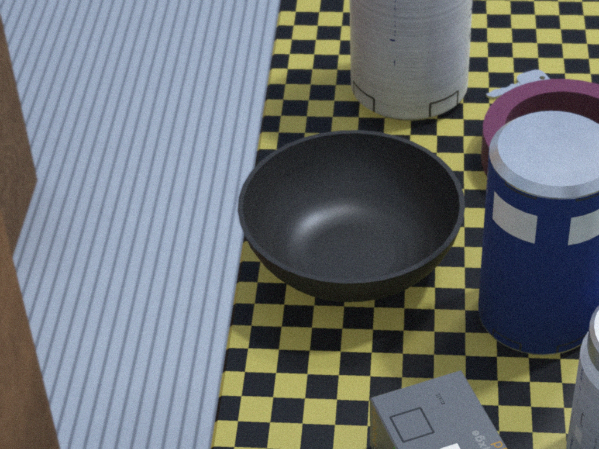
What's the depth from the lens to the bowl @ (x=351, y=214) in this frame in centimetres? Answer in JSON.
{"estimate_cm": 84}
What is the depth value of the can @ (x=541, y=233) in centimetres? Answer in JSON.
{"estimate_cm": 69.5}
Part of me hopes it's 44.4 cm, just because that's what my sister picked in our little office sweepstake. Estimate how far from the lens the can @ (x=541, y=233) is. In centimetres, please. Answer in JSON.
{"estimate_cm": 69.5}
